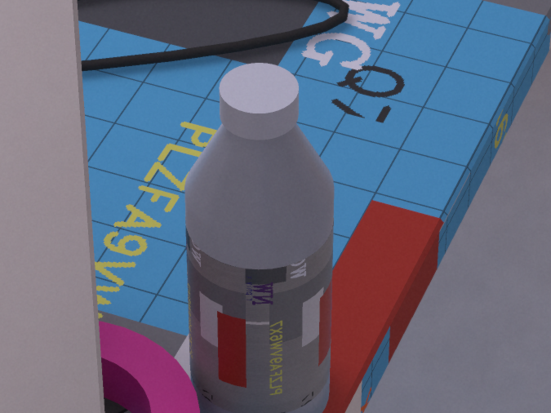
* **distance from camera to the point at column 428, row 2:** 122.9 centimeters.
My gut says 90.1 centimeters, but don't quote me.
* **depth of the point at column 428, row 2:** 122.9 centimeters.
